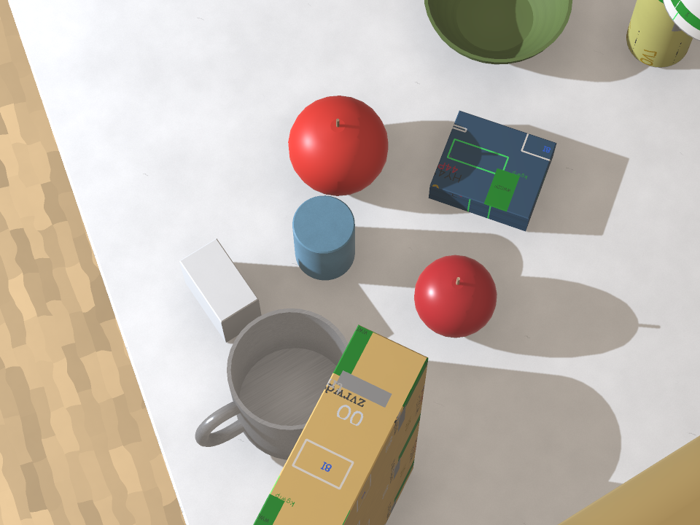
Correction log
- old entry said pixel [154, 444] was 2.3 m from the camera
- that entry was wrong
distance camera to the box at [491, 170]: 1.29 m
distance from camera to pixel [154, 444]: 1.96 m
